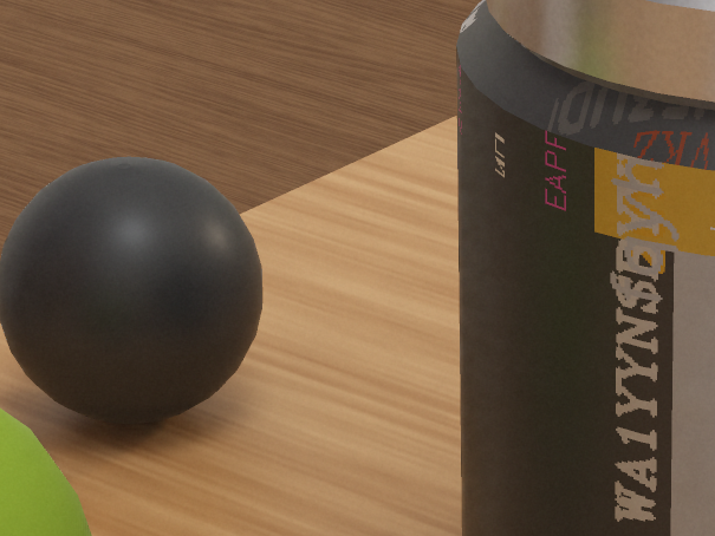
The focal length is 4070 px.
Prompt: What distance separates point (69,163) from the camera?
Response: 116.9 inches

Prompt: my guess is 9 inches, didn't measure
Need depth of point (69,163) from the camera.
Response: 116.9 inches

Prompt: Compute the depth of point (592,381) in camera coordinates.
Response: 19.1 inches

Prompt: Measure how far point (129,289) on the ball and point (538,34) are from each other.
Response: 4.8 inches

